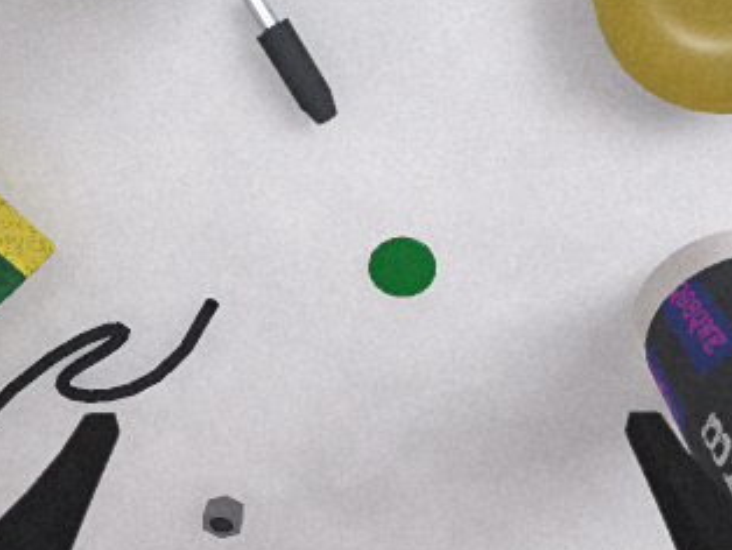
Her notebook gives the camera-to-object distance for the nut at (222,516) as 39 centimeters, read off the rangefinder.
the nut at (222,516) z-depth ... 39 centimeters
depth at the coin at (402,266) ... 30 centimeters
